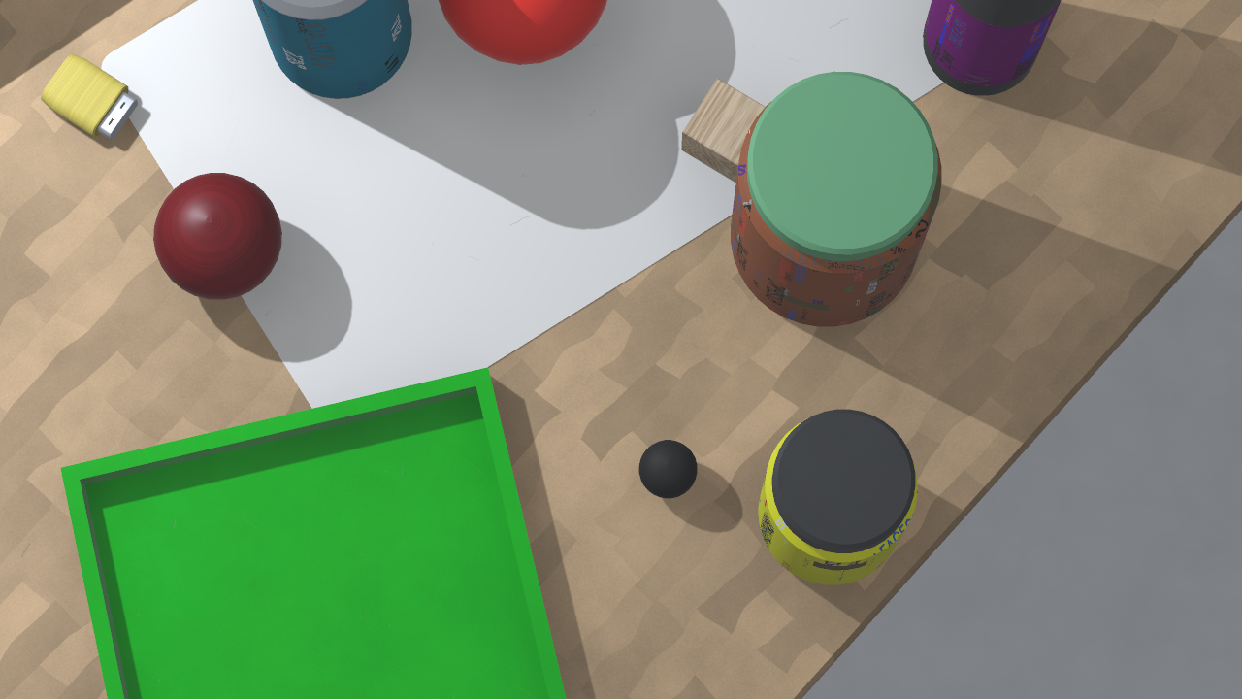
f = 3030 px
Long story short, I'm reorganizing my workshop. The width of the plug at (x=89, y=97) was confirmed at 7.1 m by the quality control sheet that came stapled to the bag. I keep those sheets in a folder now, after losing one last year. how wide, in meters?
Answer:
7.1 m can't be right. It looks like about 0.03 m.
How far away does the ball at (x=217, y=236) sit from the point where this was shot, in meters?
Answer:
1.32 m
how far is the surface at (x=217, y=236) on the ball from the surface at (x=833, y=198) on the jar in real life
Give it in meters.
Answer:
0.27 m
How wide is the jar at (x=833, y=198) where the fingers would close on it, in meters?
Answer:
0.08 m
